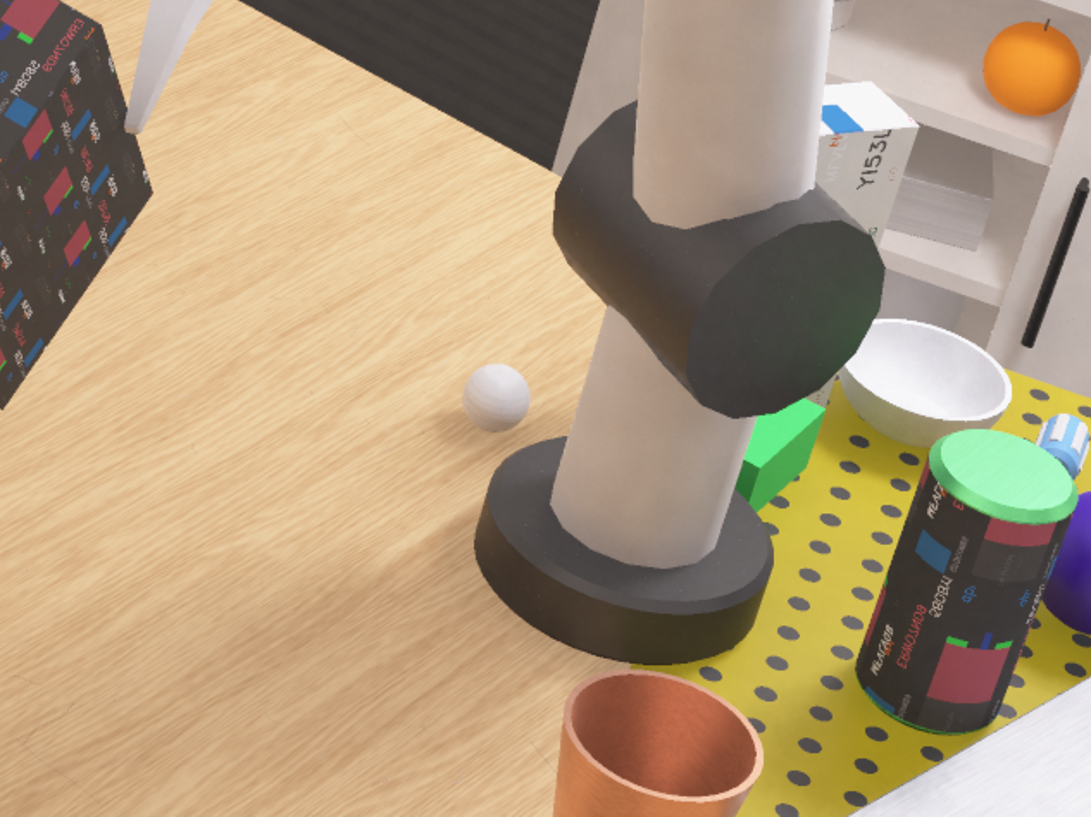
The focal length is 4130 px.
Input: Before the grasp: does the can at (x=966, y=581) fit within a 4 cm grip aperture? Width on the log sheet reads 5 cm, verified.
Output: Nope
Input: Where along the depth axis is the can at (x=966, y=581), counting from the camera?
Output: Roughly 136 cm
